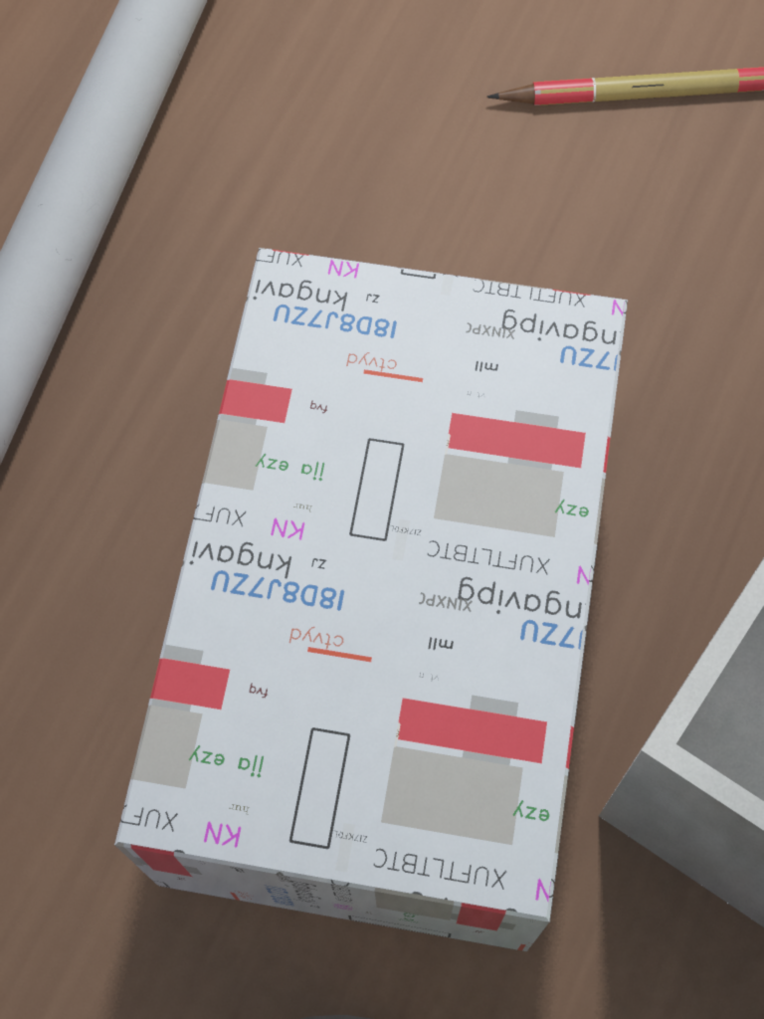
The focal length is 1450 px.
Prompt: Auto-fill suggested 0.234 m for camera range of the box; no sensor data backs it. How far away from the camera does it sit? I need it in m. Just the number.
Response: 0.339

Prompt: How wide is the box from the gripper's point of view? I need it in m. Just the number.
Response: 0.096

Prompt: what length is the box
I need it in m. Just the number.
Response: 0.165

